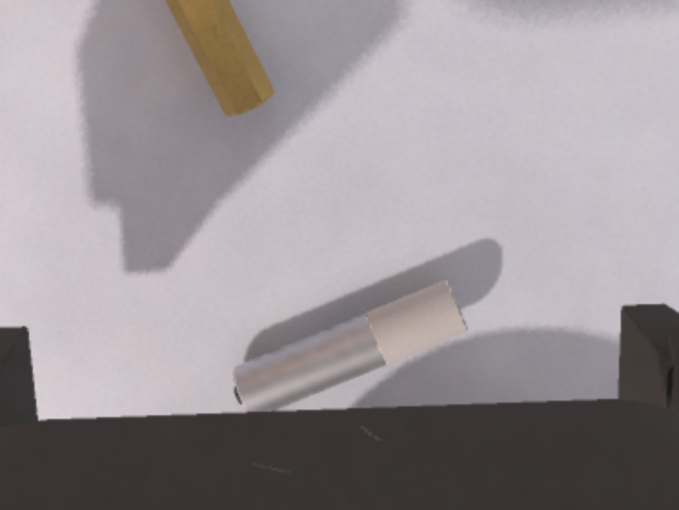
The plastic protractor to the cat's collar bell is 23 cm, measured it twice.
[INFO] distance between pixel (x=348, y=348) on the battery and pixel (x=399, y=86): 4.9 cm
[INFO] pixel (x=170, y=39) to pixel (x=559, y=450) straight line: 10.9 cm
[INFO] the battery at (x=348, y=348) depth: 19.2 cm
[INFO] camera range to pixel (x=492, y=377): 20.7 cm
